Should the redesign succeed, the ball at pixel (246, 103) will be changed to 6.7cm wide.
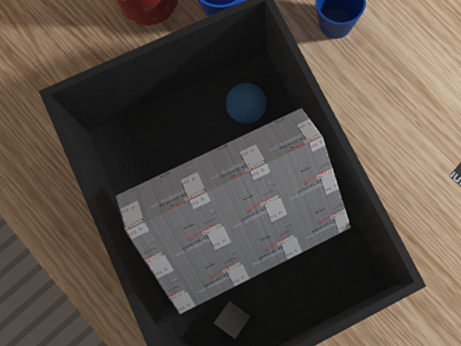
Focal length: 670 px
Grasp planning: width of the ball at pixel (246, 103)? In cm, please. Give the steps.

Depth ≈ 92.2 cm
Endpoints: (226, 103), (266, 103)
Size in the image = 266 − 226 = 40 px
Actual size = depth × size in the image ÷ focal length = 92.2 × 40 ÷ 670 = 5.5 cm
